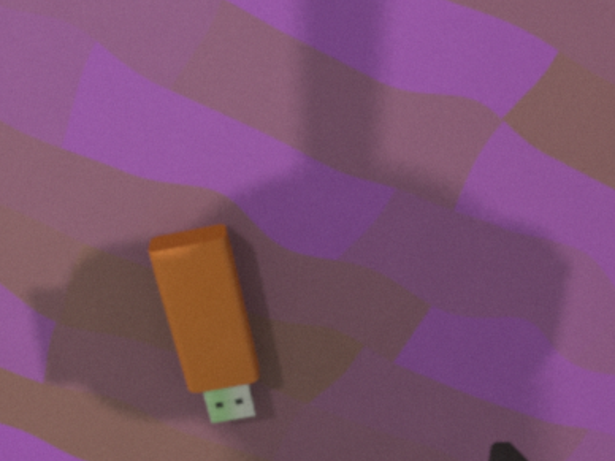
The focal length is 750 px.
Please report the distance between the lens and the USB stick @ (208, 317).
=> ~7.1 inches
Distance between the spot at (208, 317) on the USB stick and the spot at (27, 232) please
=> ~1.9 inches
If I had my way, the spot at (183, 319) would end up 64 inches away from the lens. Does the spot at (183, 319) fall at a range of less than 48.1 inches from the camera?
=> yes
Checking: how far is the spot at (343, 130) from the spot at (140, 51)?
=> ~1.9 inches
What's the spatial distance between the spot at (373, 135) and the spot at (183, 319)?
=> ~2.4 inches
